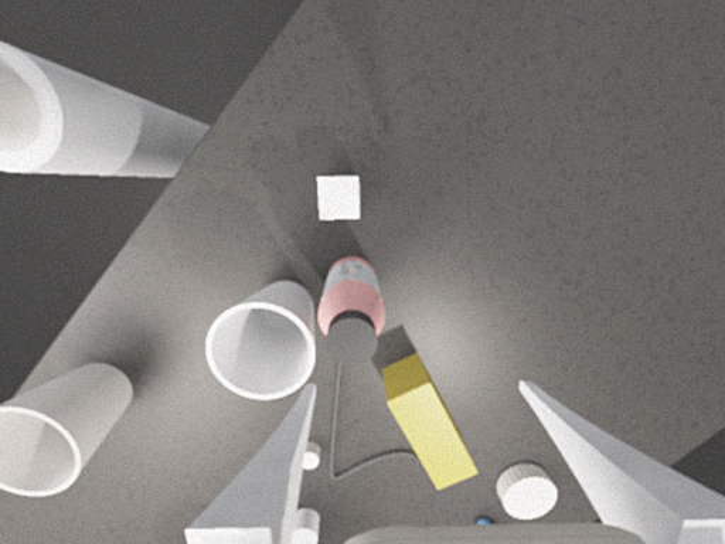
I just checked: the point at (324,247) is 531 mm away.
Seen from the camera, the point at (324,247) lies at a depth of 531 mm.
